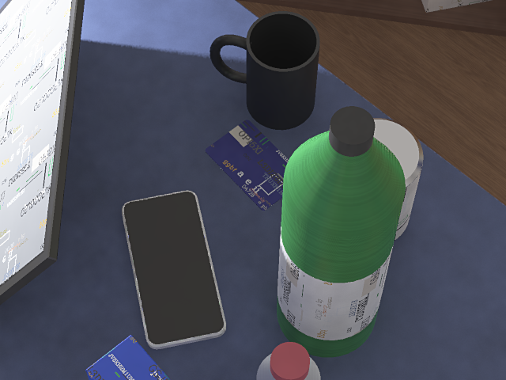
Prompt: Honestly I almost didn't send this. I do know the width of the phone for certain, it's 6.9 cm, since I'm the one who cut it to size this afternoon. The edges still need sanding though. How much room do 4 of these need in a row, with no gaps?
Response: That would be 27.6 cm.

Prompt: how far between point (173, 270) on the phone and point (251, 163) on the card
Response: 13.3 cm

